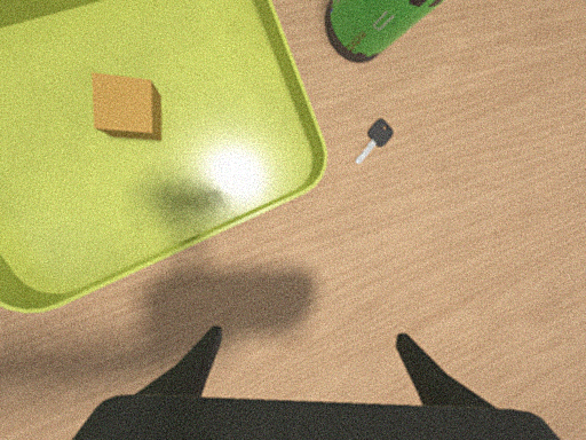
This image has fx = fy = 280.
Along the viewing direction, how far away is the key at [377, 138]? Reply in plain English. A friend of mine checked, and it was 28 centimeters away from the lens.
The z-distance from the camera to the key at [377, 138] is 28 centimeters.
